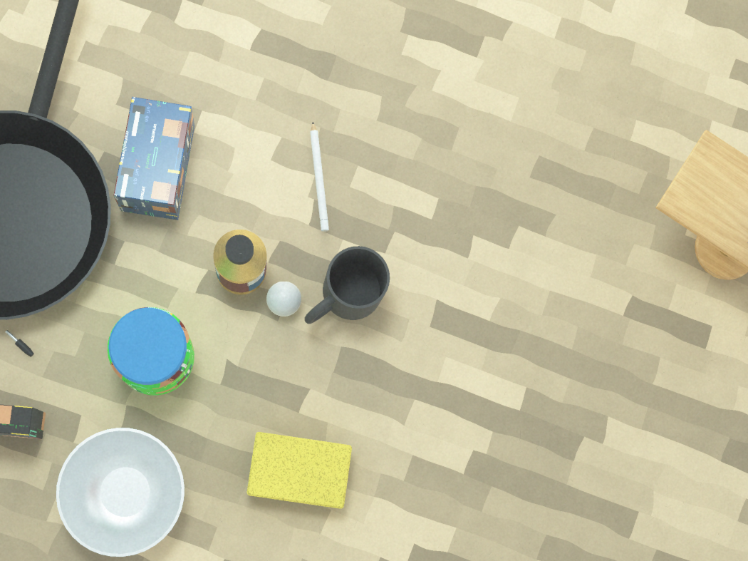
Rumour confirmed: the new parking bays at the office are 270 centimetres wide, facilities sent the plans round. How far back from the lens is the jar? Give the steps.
Actual size ≈ 9.8 cm
Edges: (120, 319), (183, 382)
Apparent size = sqrt((183 - 120)^2 + (382 - 319)^2) = 89 px
Focal length ≈ 1220 px
Distance = focal length * actual size / apparent size = 1220 * 9.8 / 89 = 134.3 cm
